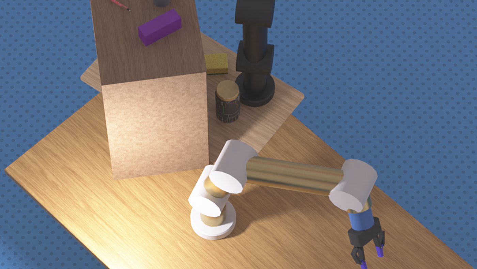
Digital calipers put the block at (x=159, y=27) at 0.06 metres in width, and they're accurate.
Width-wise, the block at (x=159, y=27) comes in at 0.06 metres.
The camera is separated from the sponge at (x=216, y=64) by 5.41 metres.
